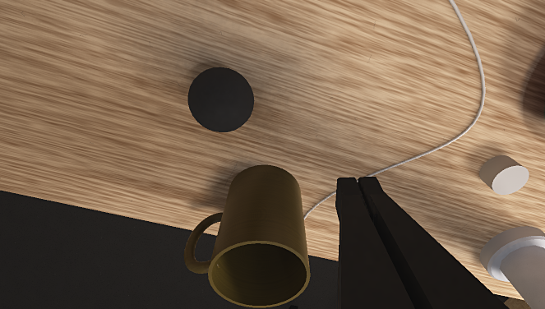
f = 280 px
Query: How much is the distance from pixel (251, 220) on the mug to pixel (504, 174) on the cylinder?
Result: About 0.276 m.
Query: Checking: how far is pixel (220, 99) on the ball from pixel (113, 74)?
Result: About 0.122 m.
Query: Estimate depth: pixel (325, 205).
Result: About 0.342 m.
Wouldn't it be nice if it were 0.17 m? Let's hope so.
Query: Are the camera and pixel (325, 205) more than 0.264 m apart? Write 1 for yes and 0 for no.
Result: 1
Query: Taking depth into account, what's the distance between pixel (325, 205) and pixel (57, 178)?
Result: About 0.31 m.
